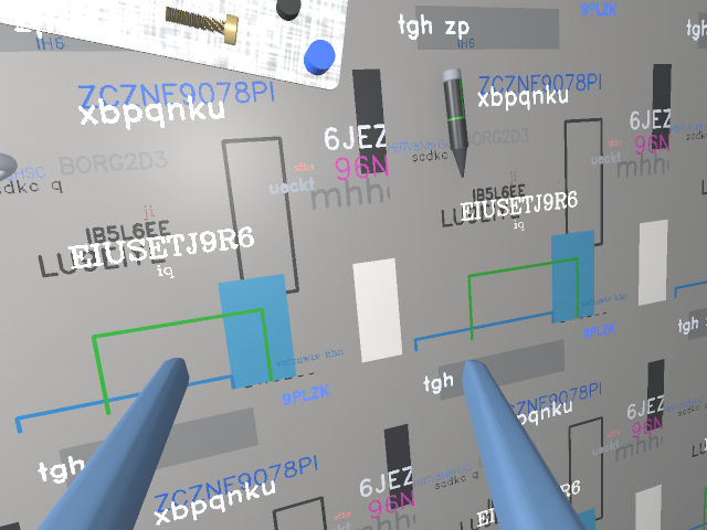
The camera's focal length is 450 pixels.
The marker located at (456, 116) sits 37.3cm from the camera.
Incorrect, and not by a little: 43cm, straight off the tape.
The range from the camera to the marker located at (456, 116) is 43cm.
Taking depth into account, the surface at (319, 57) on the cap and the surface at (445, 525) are 51cm apart.
